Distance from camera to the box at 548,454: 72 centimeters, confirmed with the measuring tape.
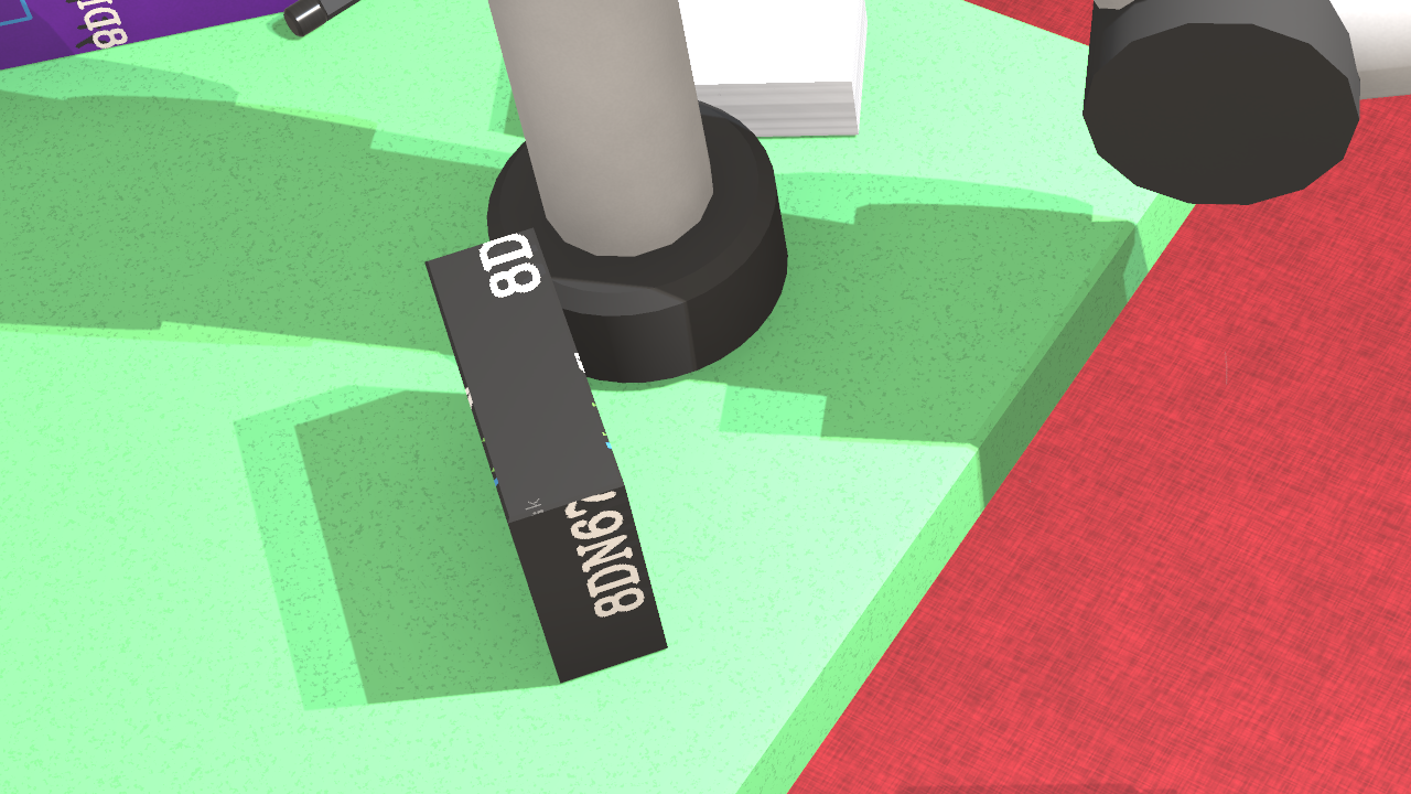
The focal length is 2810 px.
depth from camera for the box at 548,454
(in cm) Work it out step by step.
Distance from the camera ≈ 72.0 cm (given)
So the depth is 72.0 cm.
